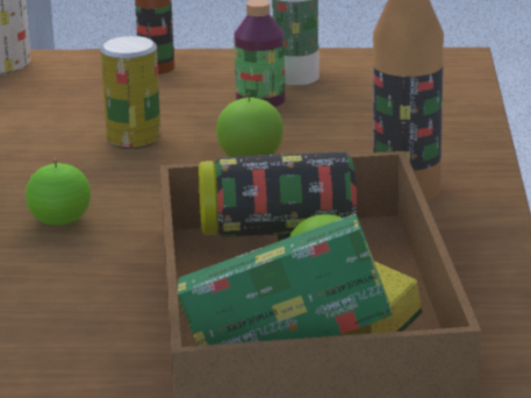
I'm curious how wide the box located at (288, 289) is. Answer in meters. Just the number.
0.08

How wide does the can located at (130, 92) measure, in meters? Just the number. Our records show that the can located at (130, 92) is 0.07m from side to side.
0.07

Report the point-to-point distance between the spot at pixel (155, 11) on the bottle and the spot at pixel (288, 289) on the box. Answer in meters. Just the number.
0.89

